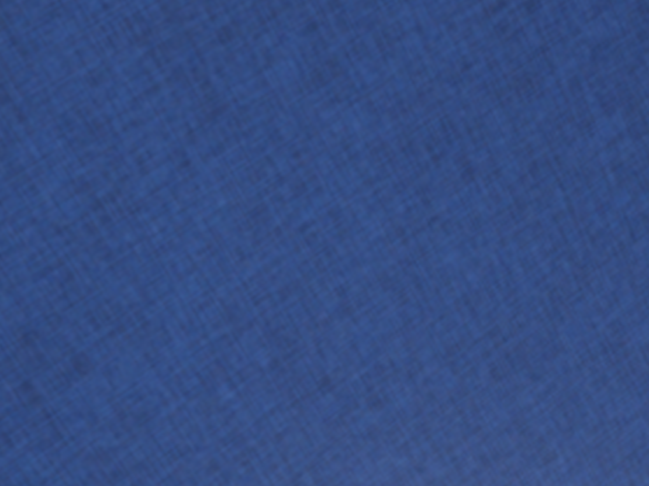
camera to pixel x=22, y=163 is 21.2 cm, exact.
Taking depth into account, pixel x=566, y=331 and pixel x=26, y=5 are 17.6 cm apart.
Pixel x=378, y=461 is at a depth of 25.3 cm.
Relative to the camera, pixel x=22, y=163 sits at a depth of 21.2 cm.
